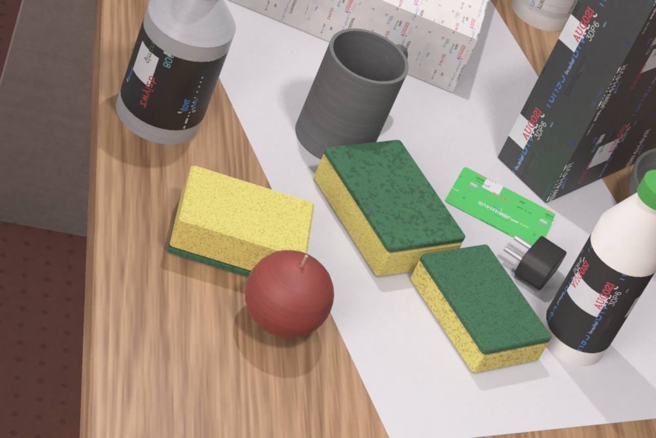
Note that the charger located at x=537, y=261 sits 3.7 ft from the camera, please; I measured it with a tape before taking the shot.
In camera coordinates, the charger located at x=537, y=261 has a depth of 3.7 ft.
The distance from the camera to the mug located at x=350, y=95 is 3.7 ft.
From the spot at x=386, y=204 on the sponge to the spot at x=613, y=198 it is 0.6 ft.
